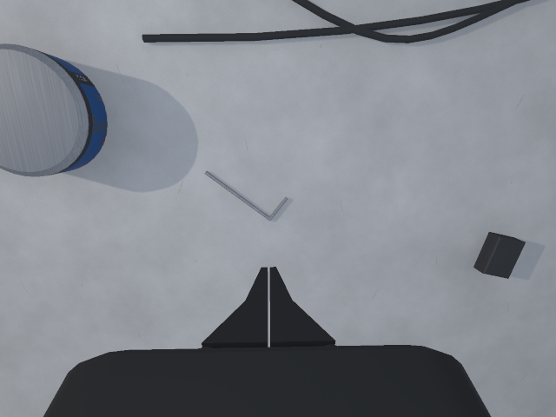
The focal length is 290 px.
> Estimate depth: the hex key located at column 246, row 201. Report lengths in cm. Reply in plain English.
In camera coordinates, the hex key located at column 246, row 201 has a depth of 25.1 cm.
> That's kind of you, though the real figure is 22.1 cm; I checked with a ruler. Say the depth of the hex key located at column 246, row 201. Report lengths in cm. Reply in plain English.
Along the camera's viewing axis, the hex key located at column 246, row 201 is 22.1 cm out.
